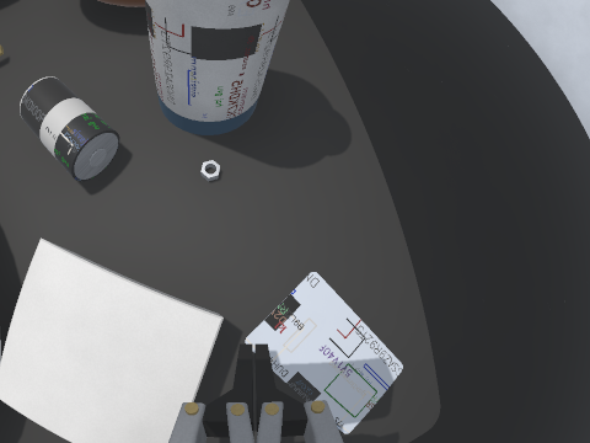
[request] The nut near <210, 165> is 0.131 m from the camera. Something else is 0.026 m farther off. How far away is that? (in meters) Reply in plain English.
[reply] It works out to 0.157 m.
